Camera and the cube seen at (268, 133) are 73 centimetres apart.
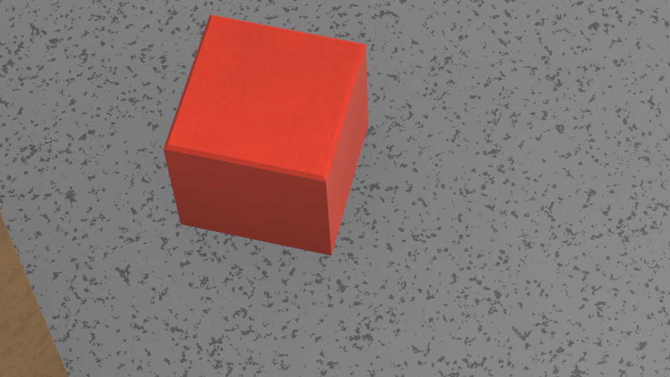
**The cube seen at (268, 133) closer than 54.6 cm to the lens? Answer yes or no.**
no

